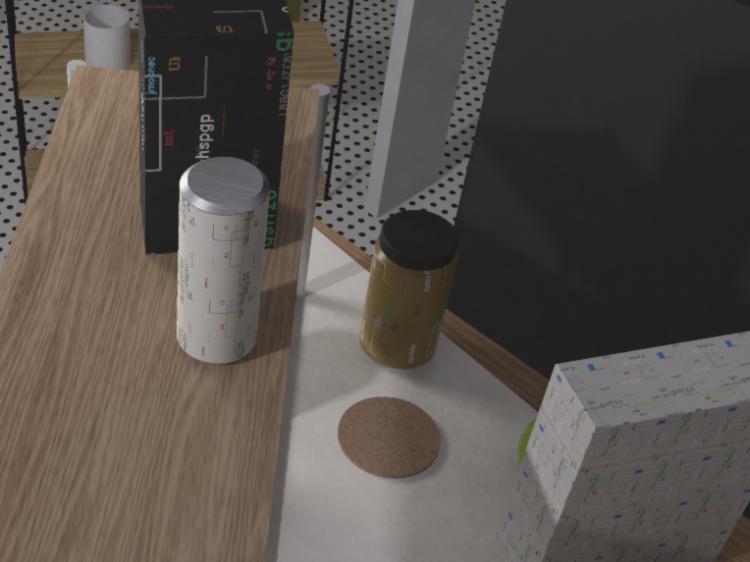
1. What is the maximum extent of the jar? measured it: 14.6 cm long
14.6 cm
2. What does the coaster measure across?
8.9 cm
